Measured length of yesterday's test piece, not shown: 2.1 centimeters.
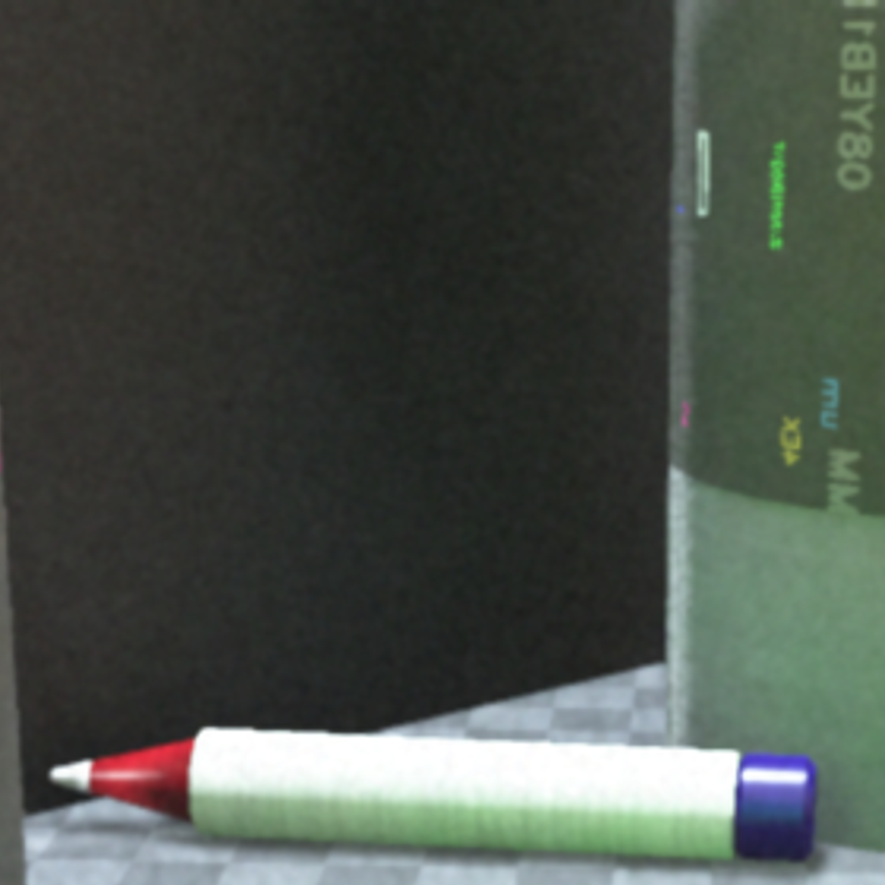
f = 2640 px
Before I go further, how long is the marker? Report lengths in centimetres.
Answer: Around 9 centimeters
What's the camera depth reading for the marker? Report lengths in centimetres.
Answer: Around 30.2 centimeters
